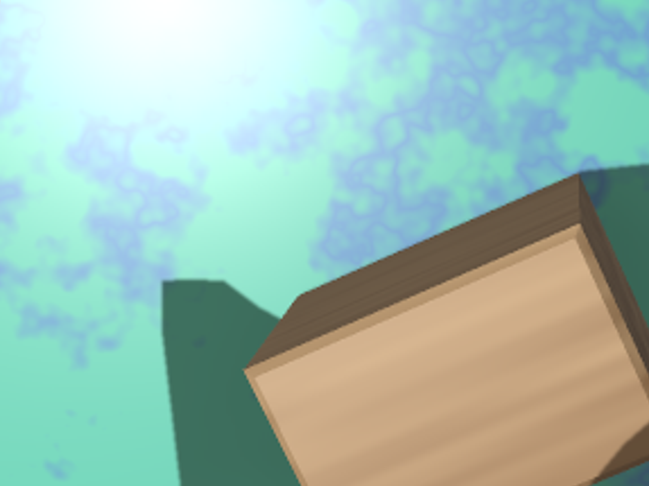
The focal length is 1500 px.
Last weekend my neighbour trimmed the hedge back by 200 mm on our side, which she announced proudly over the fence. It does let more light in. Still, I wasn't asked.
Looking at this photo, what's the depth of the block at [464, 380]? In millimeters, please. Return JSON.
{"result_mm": 135}
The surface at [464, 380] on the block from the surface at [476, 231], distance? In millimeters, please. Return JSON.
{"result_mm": 22}
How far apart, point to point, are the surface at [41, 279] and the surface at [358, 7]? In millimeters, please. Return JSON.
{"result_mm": 46}
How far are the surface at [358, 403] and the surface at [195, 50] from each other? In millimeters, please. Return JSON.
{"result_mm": 46}
